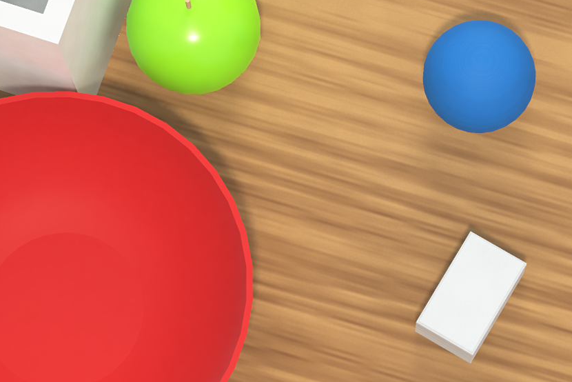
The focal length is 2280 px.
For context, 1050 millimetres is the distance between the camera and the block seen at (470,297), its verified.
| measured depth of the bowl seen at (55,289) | 1078 millimetres |
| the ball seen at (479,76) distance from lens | 1048 millimetres |
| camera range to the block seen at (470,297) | 1050 millimetres |
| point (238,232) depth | 1030 millimetres |
